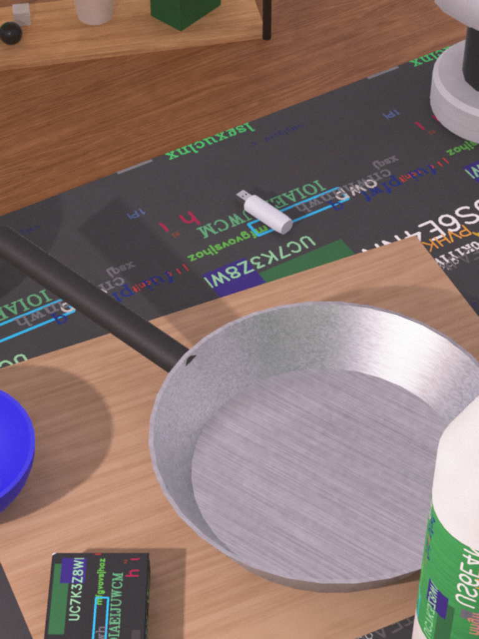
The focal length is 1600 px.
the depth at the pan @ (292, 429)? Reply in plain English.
The scene depth at the pan @ (292, 429) is 43.6 inches.

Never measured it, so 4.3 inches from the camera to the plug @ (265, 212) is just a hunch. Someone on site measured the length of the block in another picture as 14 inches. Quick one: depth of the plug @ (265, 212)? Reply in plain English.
Measured from the camera, the plug @ (265, 212) is 49.2 inches away.

